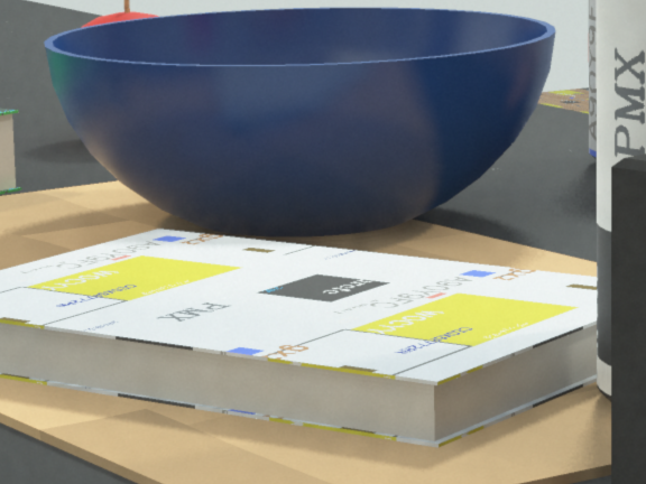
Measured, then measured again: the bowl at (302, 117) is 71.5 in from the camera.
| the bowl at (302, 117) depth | 71.5 in. |
